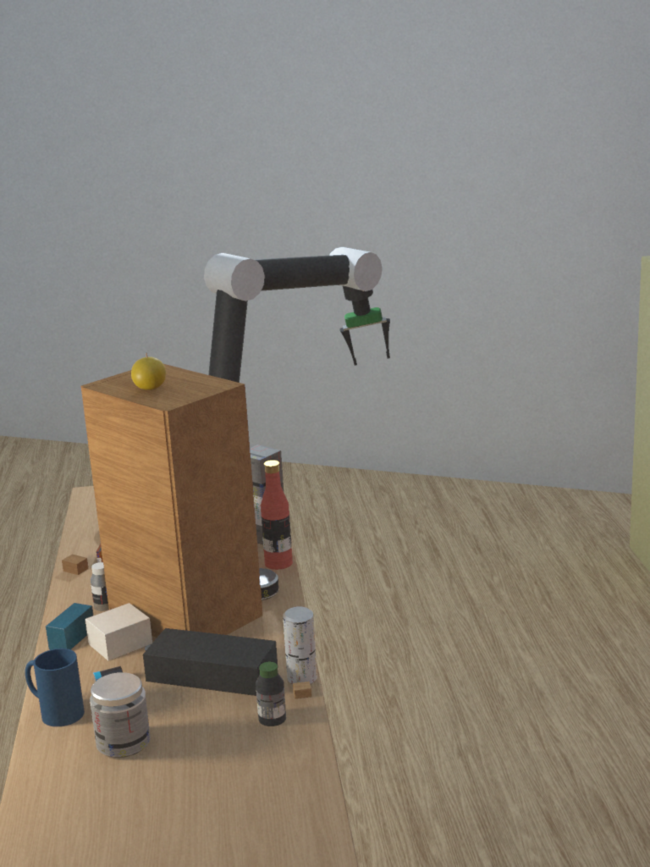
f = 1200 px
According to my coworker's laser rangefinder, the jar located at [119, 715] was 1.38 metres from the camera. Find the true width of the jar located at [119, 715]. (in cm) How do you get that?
Distance from the camera: about 138.0 cm (your figure)
Edge pixels: (92, 718), (146, 711)
Size in pixels = sqrt((146 - 92)^2 + (718 - 711)^2) = 54 px
Real size = distance from the camera * size in pixels / focal length = 138.0 * 54 / 1200 = 6.2 cm
